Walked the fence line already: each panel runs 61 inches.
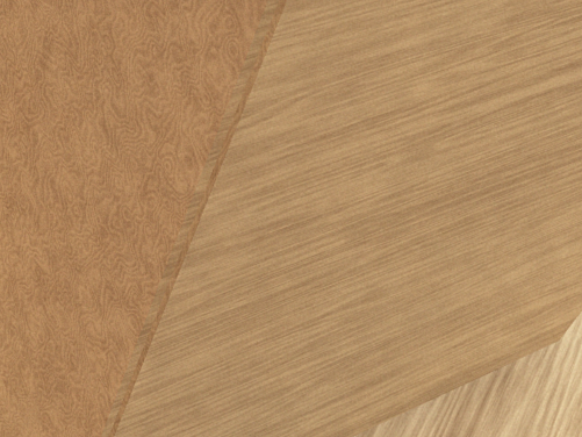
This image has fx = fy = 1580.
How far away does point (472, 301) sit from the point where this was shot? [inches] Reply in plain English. That's 37.9 inches.
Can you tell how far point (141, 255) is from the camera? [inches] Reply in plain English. Its depth is about 27.9 inches.
